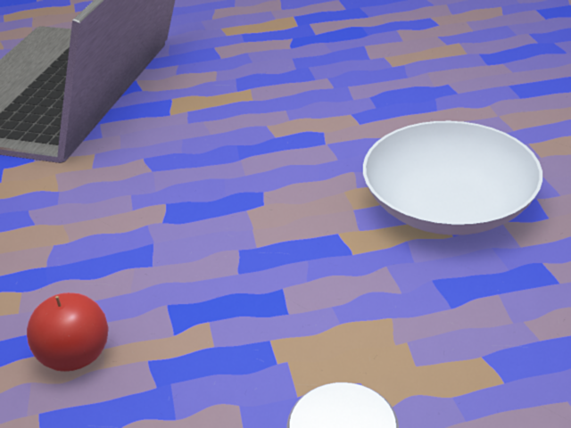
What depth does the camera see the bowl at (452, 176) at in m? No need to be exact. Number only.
0.88
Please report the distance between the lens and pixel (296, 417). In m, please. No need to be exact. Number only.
0.51
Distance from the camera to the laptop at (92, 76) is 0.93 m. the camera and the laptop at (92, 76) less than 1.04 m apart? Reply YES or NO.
YES
